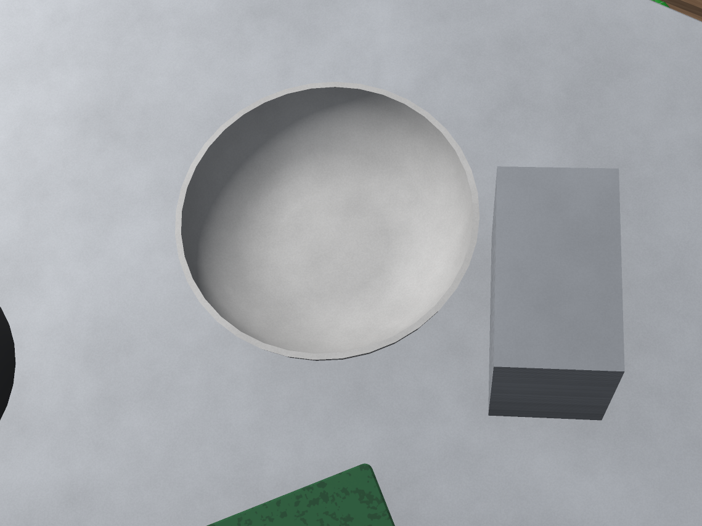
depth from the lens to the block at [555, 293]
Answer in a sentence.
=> It's roughly 48 centimeters from the lens.
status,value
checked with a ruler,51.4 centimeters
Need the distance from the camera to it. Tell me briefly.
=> Depth: 51.4 centimeters.
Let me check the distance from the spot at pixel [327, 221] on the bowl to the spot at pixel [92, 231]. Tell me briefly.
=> Straight line: 13.4 centimeters.
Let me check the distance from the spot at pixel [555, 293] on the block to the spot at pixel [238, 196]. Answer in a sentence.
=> It comes to 19.7 centimeters.
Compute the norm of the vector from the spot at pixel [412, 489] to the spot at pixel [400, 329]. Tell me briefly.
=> 8.1 centimeters
